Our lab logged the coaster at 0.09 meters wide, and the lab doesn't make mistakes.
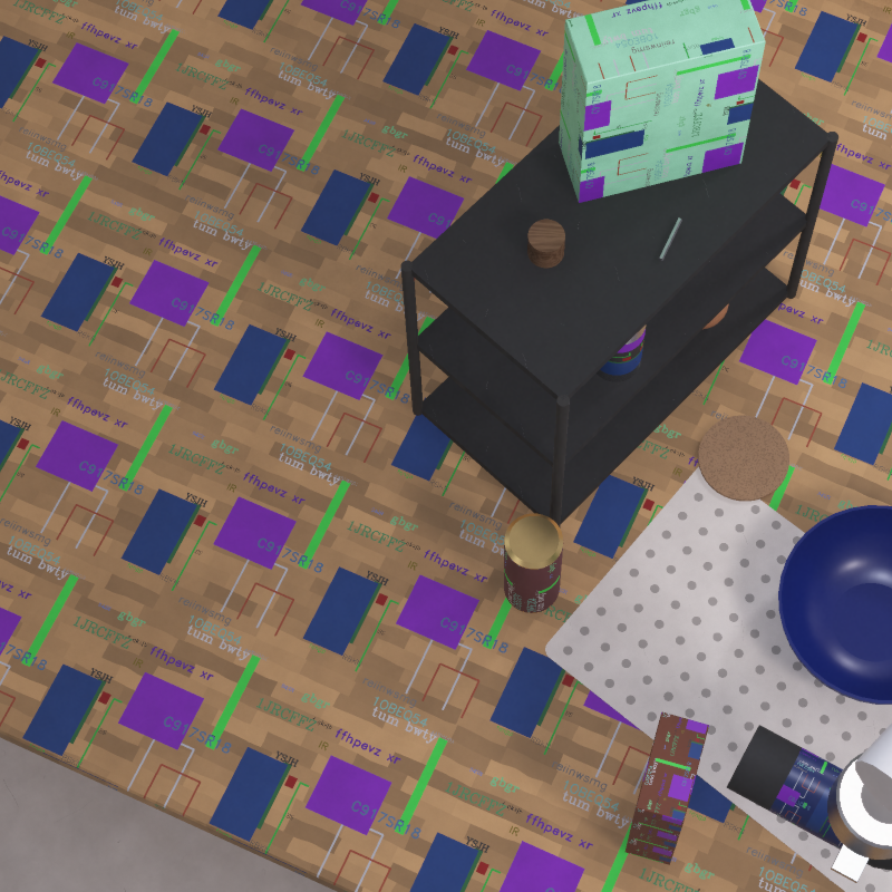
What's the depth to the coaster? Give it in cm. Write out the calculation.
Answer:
Real span = 9.0 cm (given)
Opposite edges: (698, 458), (788, 458)
Apparent span = 788 - 698 = 90 px
Focal length ≈ 2310 px
Distance = focal length · real span / apparent span = 2310 · 9.0 / 90 = 231.0 cm
